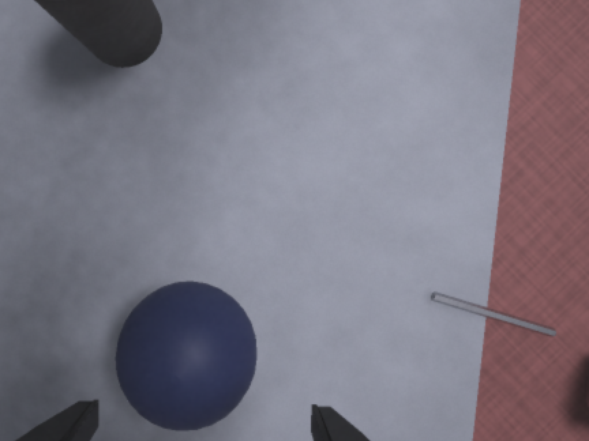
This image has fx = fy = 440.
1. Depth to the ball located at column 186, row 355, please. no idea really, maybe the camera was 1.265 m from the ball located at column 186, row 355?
0.18 m
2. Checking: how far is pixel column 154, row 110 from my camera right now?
0.238 m
